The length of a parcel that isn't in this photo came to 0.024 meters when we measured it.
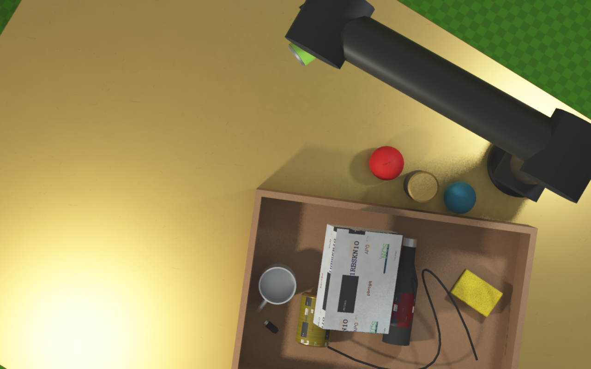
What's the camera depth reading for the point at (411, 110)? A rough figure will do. 2.8 meters
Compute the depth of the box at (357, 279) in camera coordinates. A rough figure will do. 2.7 meters
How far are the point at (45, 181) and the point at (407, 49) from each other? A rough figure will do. 1 meter
